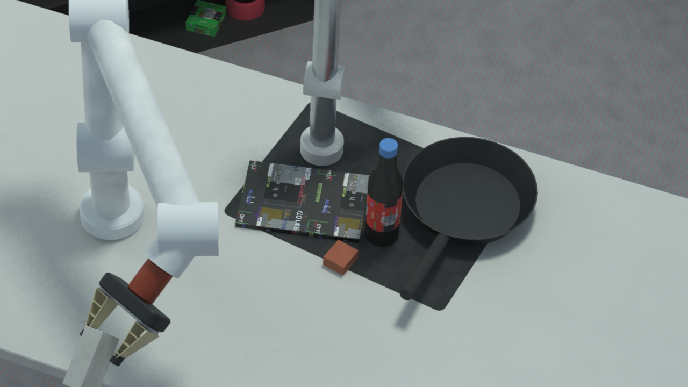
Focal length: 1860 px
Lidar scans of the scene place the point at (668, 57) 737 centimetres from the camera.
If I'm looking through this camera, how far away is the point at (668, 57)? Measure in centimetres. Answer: 737 centimetres
